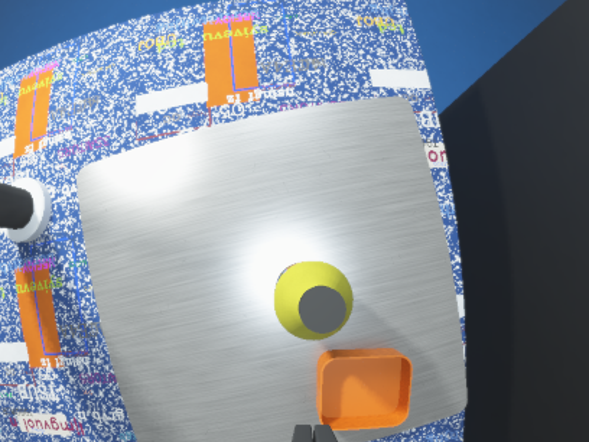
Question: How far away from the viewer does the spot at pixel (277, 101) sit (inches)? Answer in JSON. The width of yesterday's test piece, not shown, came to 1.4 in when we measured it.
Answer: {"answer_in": 17.2}

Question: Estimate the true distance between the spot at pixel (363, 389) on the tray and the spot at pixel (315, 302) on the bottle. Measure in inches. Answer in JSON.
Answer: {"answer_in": 9.6}

